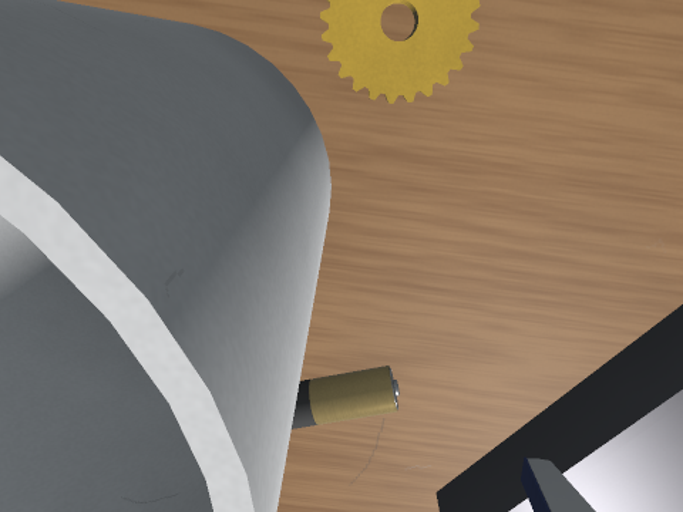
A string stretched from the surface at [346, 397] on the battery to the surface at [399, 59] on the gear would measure 10 cm.
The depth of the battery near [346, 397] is 15 cm.
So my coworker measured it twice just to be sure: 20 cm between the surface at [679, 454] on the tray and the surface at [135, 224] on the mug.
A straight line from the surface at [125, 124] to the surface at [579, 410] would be 16 cm long.
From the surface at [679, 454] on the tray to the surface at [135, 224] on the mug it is 20 cm.
